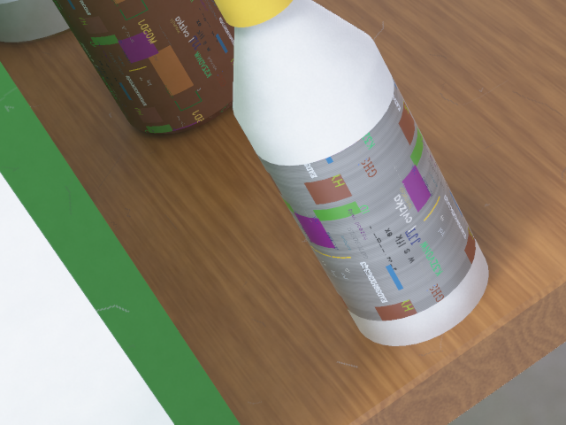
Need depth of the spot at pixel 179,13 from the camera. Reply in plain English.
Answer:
Its depth is about 0.933 metres.
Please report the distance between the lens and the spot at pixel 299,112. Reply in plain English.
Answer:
Somewhere near 0.721 metres.
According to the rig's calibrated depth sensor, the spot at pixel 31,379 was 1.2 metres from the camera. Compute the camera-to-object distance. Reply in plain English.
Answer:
According to the information above, 1.2 metres.
